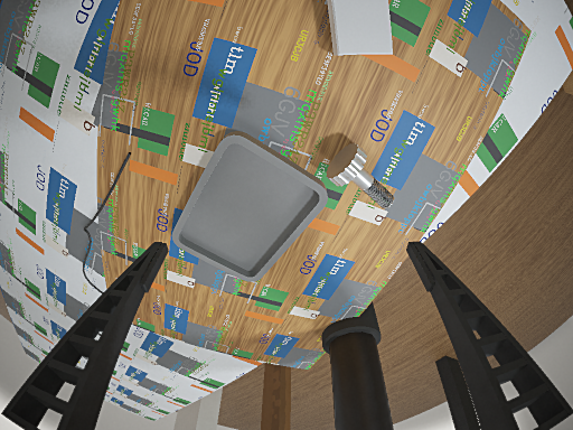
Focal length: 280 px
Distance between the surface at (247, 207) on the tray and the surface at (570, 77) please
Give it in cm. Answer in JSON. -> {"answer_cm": 173.2}
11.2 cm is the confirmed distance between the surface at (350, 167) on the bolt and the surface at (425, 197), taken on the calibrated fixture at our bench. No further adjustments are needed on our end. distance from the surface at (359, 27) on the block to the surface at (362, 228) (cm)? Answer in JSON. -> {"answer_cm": 19.6}
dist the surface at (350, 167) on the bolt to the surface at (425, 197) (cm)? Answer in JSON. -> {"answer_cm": 11.2}
